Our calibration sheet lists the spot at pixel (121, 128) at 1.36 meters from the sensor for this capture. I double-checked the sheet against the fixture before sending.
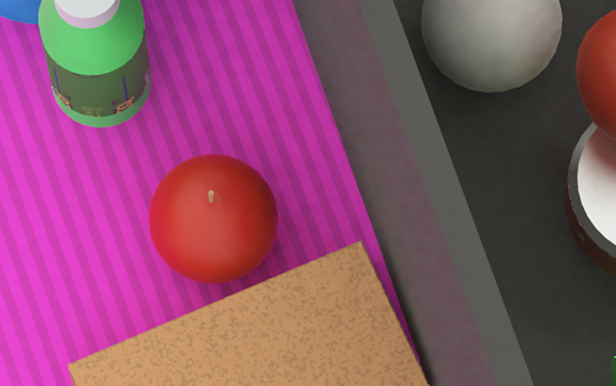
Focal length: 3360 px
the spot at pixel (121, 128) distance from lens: 1.36 meters
